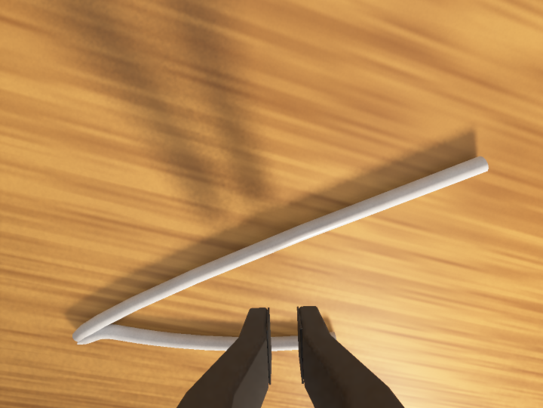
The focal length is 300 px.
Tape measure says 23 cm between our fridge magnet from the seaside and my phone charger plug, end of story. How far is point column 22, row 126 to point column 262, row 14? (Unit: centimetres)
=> 9.3 cm
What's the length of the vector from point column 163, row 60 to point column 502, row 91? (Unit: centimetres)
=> 12.1 cm
